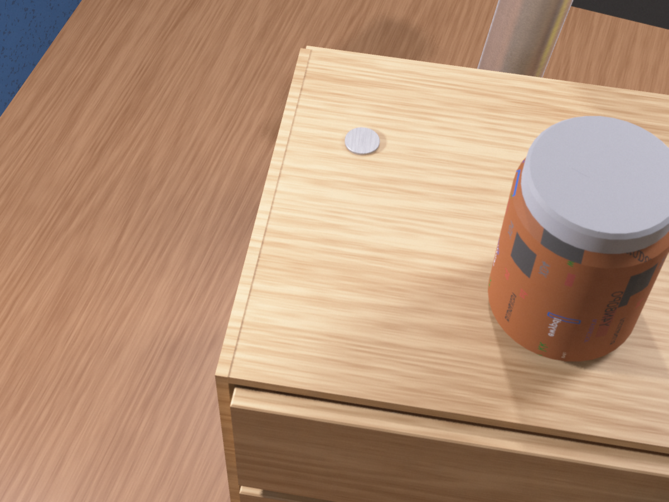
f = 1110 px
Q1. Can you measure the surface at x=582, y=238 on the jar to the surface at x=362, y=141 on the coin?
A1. 0.205 m

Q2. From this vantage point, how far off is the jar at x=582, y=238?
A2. 0.512 m

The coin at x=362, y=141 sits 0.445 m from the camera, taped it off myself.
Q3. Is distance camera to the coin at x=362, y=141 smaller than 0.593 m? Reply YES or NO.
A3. YES

